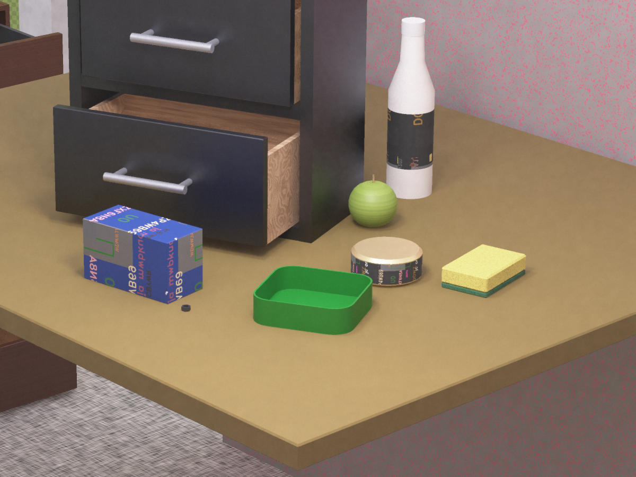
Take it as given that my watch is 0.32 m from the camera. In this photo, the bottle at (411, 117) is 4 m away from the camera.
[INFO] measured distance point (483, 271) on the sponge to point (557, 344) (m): 0.22
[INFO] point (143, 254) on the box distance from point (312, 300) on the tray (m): 0.26
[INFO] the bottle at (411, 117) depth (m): 4
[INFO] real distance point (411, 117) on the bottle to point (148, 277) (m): 0.62
